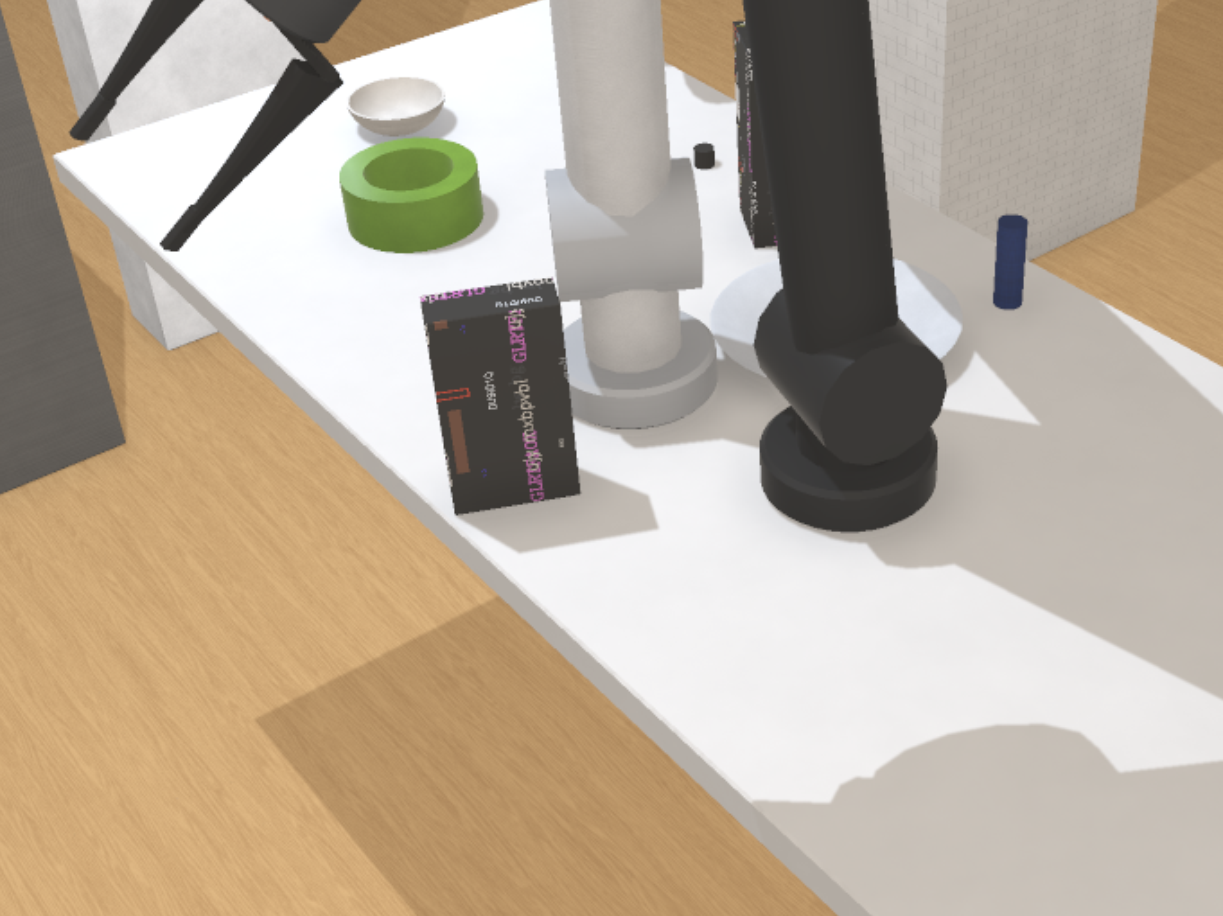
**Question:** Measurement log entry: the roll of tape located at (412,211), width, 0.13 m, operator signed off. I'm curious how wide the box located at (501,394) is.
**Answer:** approximately 0.1 m

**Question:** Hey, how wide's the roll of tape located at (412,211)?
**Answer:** 0.13 m

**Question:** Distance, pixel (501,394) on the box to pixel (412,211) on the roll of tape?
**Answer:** approximately 0.43 m

